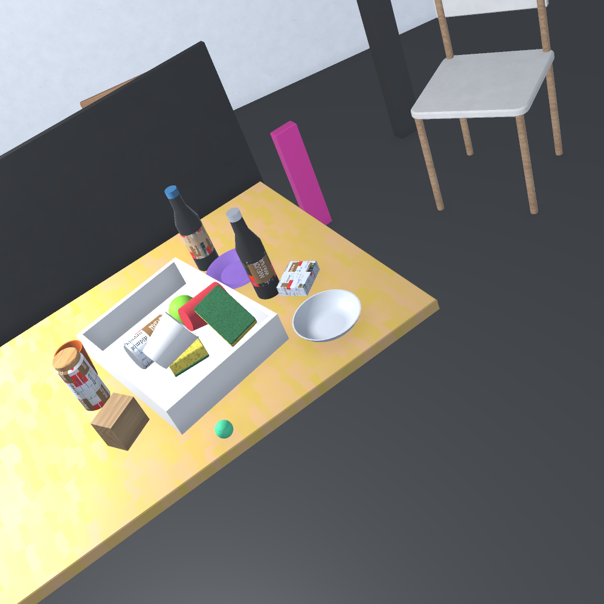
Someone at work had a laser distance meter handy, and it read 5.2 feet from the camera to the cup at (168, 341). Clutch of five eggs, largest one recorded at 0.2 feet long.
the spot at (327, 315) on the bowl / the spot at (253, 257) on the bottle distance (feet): 0.7
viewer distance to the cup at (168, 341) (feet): 5.2
